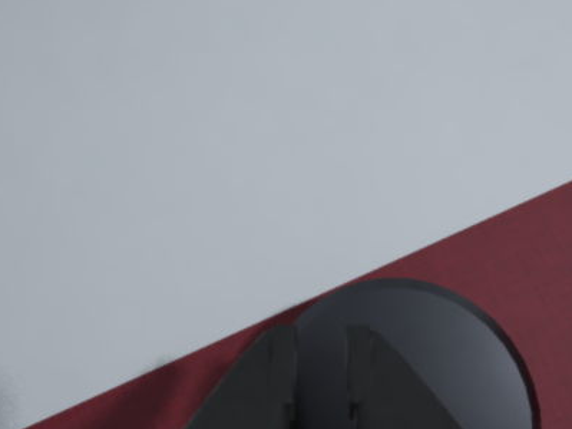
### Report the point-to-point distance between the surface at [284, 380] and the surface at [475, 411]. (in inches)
2.9 inches

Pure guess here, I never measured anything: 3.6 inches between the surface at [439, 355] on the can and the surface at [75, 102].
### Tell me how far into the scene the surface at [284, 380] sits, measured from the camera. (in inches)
4.6 inches

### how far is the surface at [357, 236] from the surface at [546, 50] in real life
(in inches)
4.4 inches

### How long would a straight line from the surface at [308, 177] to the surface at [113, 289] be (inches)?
3.5 inches

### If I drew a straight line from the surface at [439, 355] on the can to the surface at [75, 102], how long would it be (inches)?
7.2 inches

